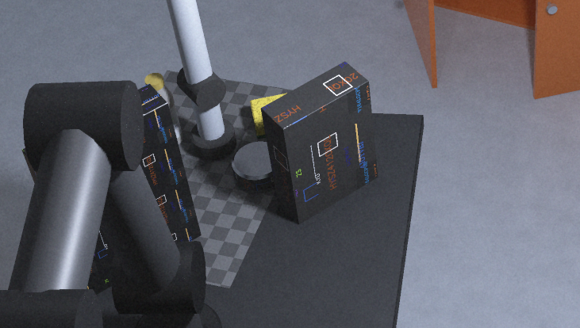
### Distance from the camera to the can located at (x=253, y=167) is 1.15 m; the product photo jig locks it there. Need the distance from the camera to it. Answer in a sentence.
It's 1.15 m, as stated.

